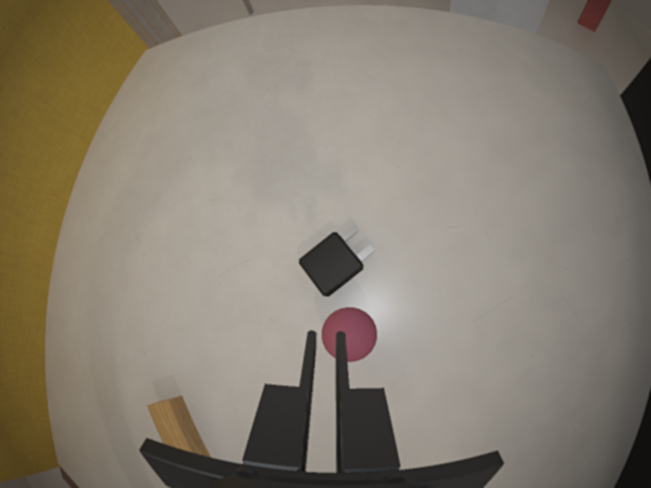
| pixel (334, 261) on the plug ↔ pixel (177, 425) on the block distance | 23cm. |
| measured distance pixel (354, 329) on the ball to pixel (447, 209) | 13cm. |
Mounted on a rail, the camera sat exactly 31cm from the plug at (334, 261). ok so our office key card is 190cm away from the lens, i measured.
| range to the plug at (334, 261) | 31cm. |
